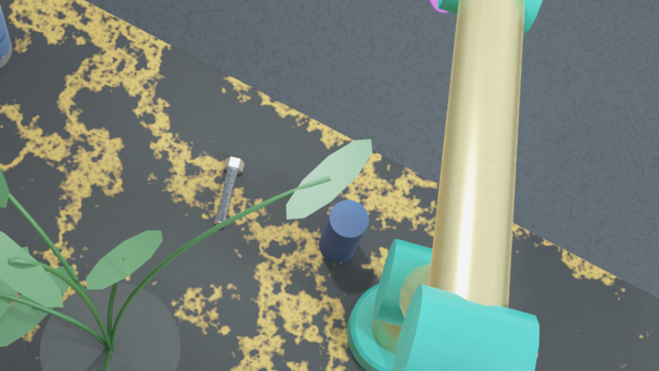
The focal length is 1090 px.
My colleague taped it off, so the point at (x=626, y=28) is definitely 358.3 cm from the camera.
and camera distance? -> 358.3 cm
